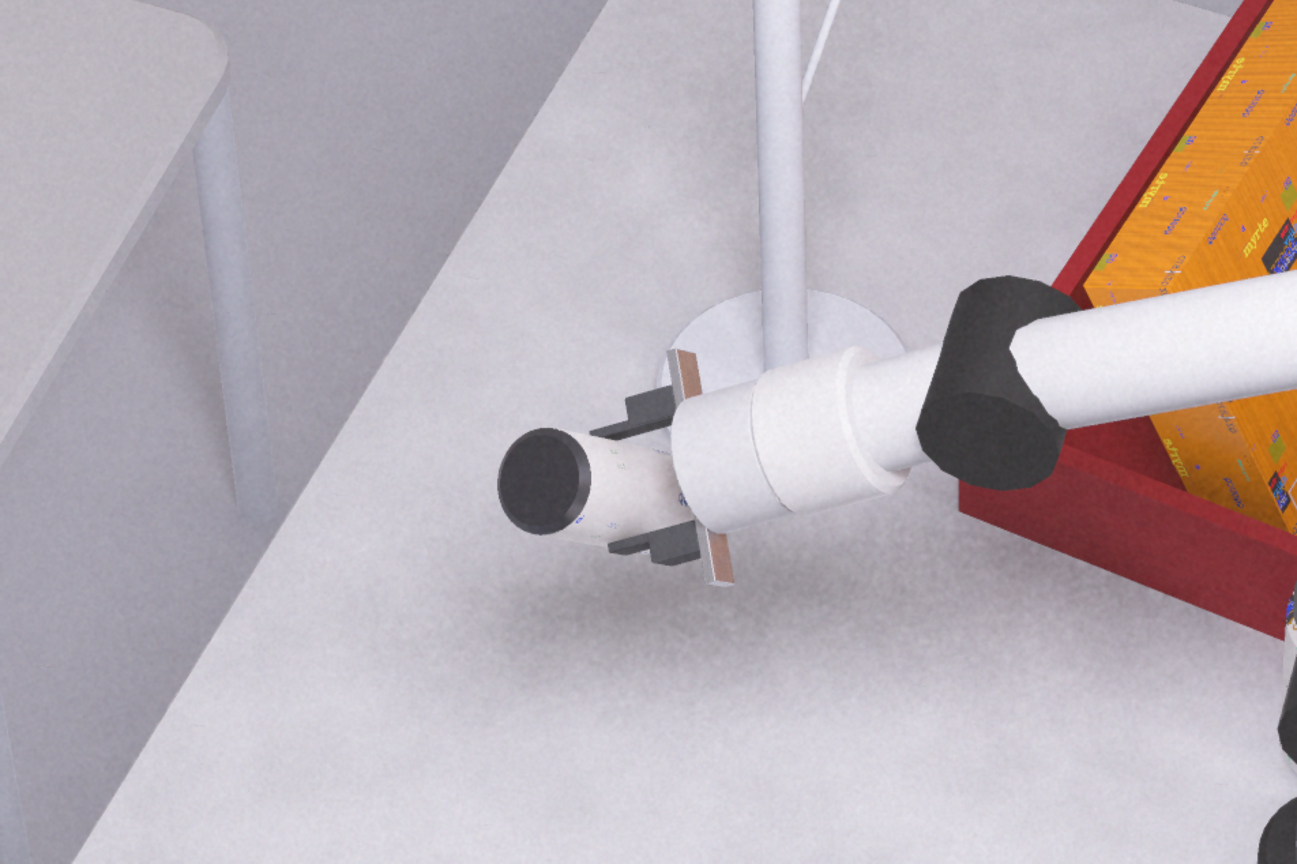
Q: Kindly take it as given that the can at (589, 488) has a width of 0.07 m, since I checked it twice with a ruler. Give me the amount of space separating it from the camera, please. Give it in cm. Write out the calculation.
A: Real size ≈ 7.0 cm (given)
Edges: (586, 543), (607, 439)
Size in the image = sqrt((607 - 586)^2 + (543 - 439)^2) = 106 px
Focal length ≈ 6380 px
Distance = focal length * real size / size in the image = 6380 * 7.0 / 106 = 421.3 cm
